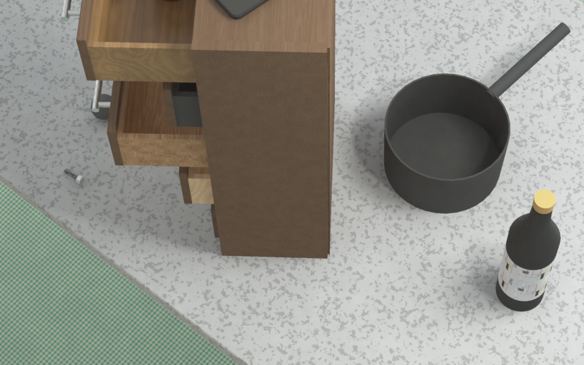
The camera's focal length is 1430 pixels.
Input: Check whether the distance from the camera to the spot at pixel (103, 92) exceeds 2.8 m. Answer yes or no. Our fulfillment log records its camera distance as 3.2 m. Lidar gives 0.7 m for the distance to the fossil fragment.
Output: yes
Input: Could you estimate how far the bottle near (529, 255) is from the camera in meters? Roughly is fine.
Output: 2.7 m
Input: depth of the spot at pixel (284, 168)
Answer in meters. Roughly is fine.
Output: 2.7 m
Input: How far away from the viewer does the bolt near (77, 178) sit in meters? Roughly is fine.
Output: 3.1 m
